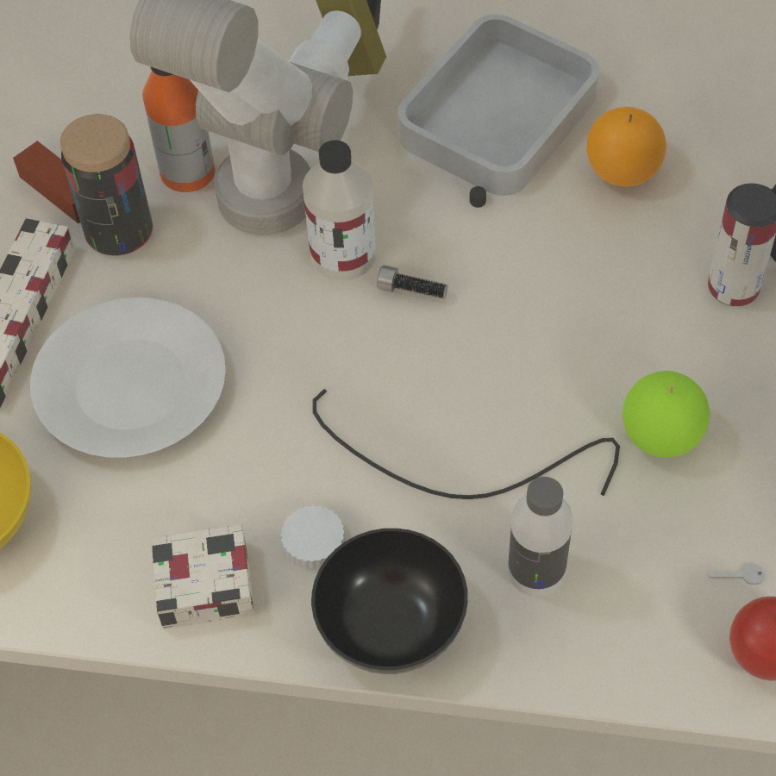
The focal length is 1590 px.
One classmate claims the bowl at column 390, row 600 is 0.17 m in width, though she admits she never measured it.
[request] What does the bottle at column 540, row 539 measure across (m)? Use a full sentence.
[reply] The width of the bottle at column 540, row 539 is 0.05 m.
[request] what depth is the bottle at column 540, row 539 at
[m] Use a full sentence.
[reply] The bottle at column 540, row 539 has a depth from the camera of 1.33 m.
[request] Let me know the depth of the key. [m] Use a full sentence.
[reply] The depth of the key is 1.43 m.
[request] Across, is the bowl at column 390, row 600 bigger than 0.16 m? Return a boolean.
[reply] False
